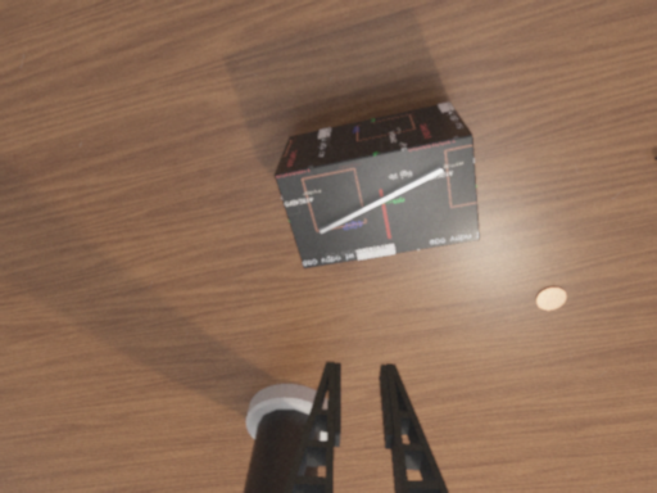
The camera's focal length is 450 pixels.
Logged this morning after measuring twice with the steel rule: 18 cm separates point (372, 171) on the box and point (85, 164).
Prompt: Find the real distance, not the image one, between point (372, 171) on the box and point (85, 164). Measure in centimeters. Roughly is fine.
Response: 18 cm

